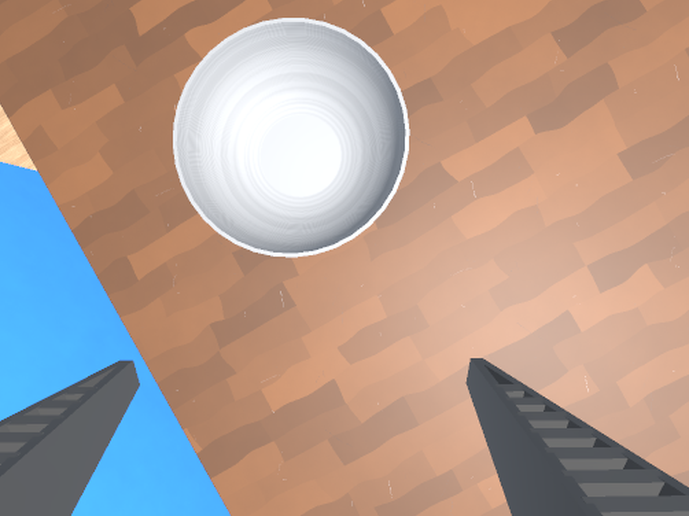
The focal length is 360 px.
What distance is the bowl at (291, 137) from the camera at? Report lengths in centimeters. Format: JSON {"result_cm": 32}
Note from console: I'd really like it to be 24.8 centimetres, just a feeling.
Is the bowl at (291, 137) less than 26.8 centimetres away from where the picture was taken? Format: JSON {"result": false}
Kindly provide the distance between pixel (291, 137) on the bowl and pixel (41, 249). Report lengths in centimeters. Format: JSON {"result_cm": 63.3}
